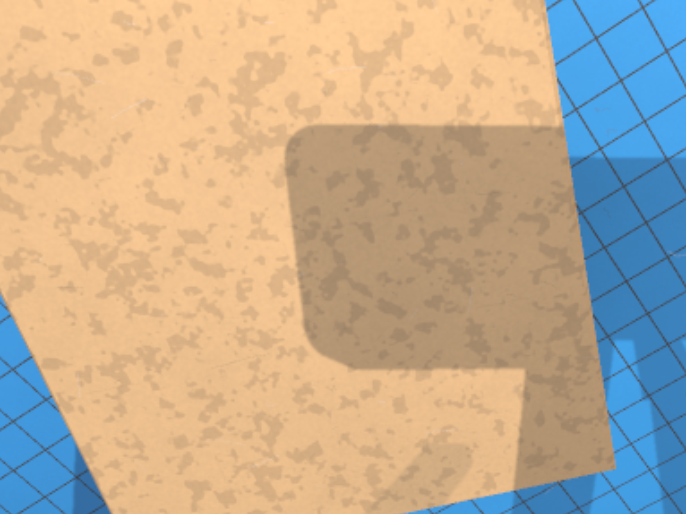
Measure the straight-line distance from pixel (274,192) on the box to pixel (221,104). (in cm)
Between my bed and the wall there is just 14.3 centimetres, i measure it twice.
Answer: 1.5
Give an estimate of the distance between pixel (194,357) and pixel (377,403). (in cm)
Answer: 3.1
